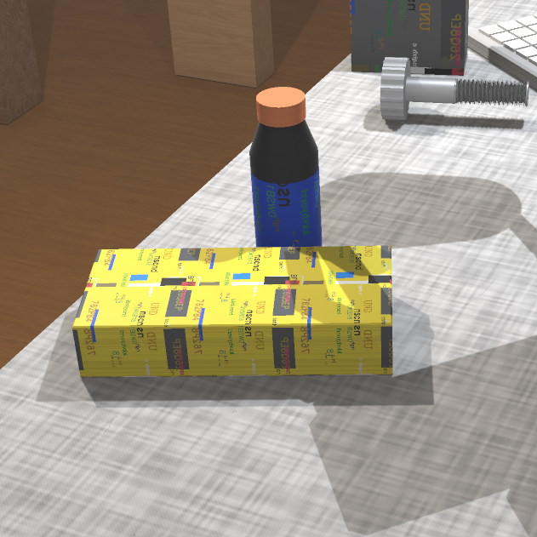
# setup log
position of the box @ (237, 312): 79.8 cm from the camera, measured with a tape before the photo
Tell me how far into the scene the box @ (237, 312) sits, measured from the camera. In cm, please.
79.8 cm
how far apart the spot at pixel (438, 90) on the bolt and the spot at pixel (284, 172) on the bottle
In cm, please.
roughly 26.2 cm
